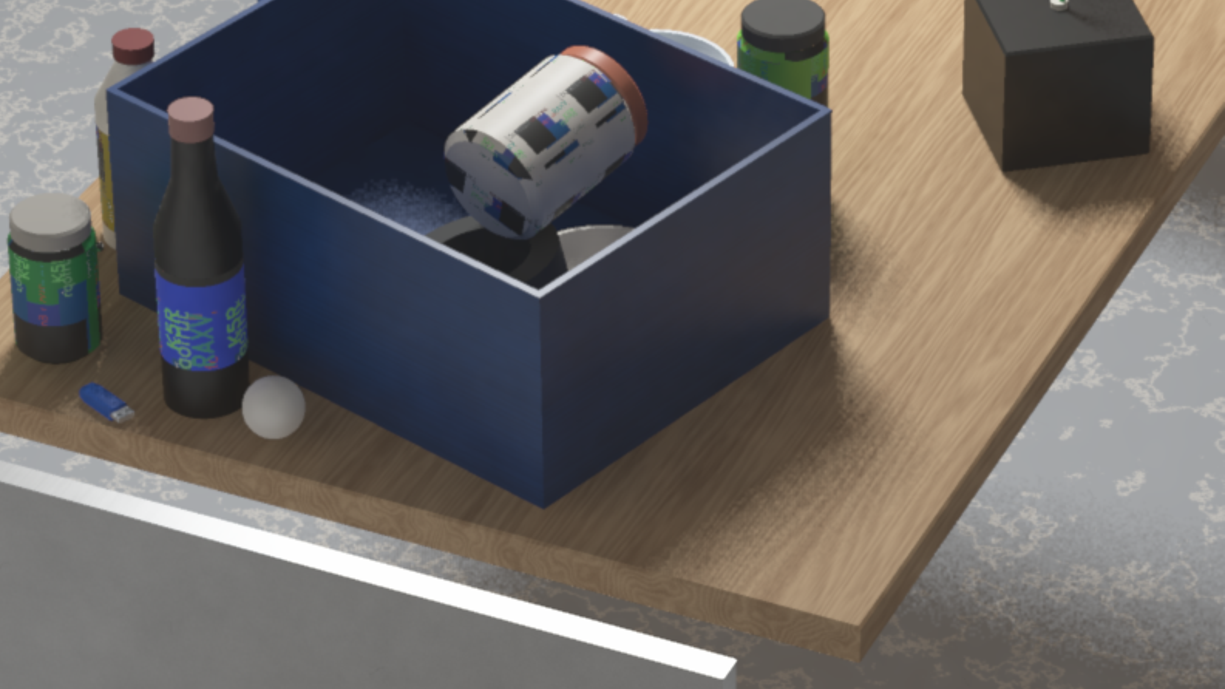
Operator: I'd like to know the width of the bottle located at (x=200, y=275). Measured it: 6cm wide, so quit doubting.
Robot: 6cm
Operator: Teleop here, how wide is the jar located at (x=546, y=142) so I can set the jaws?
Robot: 9cm
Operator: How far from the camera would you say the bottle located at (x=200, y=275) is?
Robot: 406cm
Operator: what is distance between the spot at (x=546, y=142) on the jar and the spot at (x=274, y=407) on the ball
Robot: 26cm
